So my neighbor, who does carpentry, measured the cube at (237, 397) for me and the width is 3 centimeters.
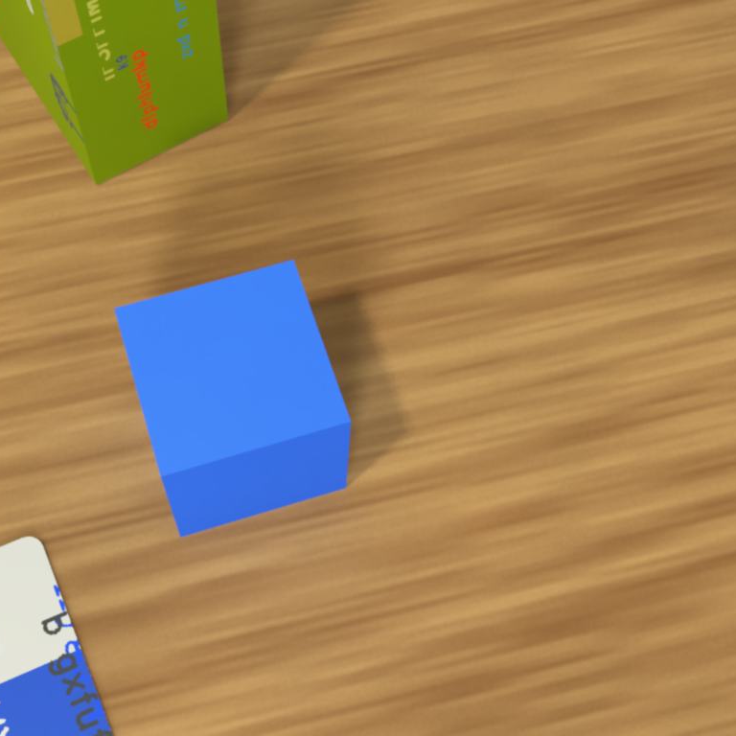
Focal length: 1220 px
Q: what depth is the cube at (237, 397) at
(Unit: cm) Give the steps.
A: Physical span = 3.0 cm (given)
Endpoints: (146, 423), (331, 370)
Span in pixels = sqrt((331 - 146)^2 + (423 - 370)^2) = 192 px
Depth = focal length * physical span / span in pixels = 1220 * 3.0 / 192 = 19.1 cm
